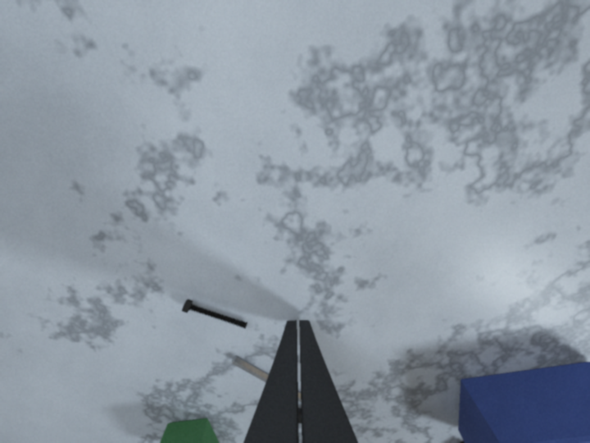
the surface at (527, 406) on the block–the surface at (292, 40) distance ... 16.9 cm.
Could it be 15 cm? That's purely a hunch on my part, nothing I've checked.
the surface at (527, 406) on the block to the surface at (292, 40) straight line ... 16.9 cm.
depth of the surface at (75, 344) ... 12 cm.
